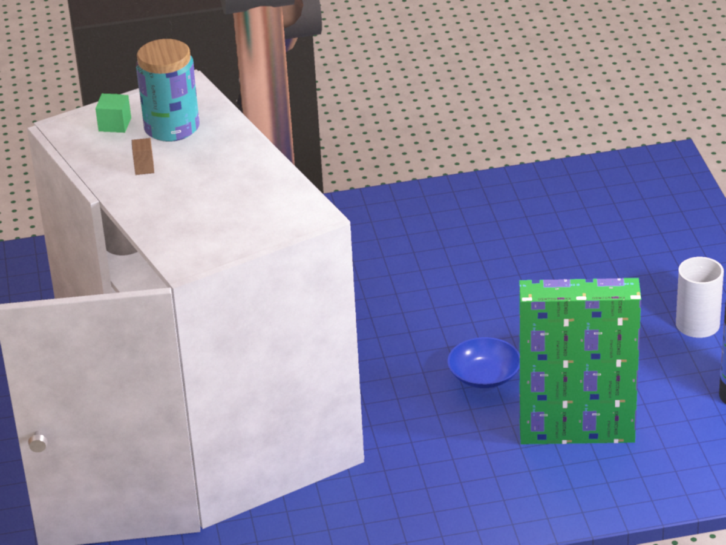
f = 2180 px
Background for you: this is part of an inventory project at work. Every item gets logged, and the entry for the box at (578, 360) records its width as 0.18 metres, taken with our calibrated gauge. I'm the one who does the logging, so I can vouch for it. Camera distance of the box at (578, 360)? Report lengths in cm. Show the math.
Physical span ≈ 18.0 cm (as stated)
Edge pixels: (520, 361), (638, 360)
Apparent span = √((638 − 520)² + (361 − 360)²) = 118 px
Distance from the camera = focal length × physical span ÷ apparent span = 2180 × 18.0 ÷ 118 = 332.5 cm
